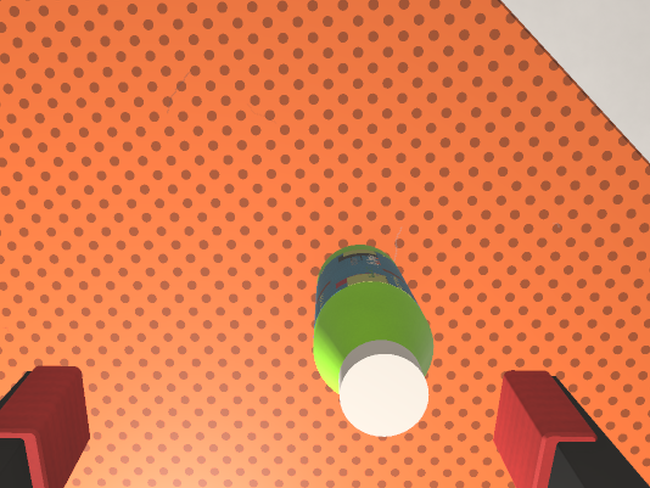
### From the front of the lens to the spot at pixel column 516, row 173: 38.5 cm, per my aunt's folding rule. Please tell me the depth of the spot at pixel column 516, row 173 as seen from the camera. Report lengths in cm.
38.5

